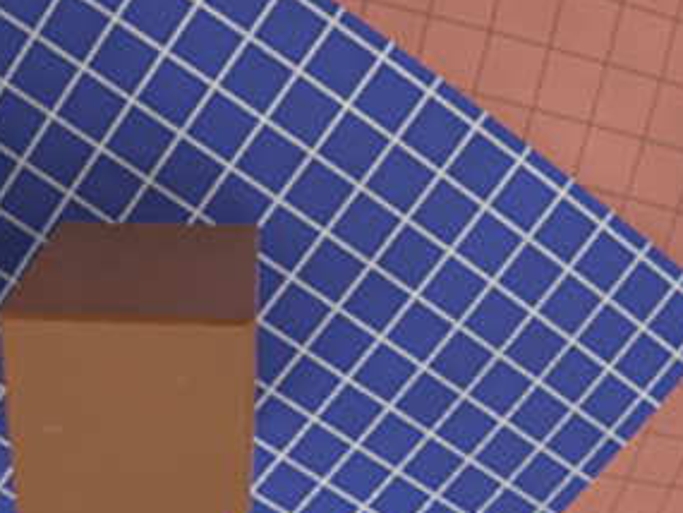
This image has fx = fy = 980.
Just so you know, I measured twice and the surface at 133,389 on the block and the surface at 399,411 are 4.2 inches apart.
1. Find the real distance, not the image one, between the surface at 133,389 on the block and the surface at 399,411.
4.2 inches
